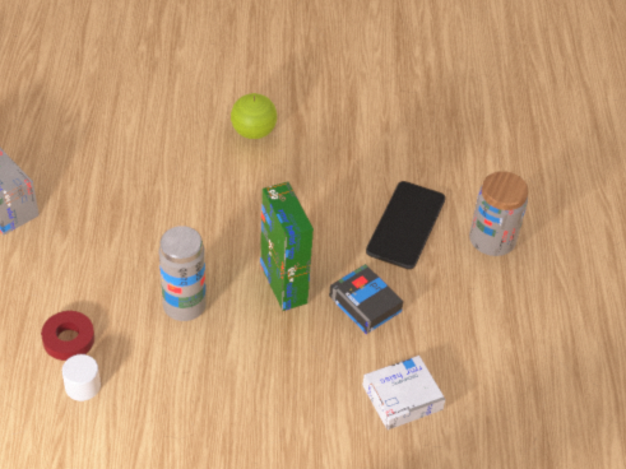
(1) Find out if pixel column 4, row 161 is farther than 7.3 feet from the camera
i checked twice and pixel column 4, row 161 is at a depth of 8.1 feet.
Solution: Yes
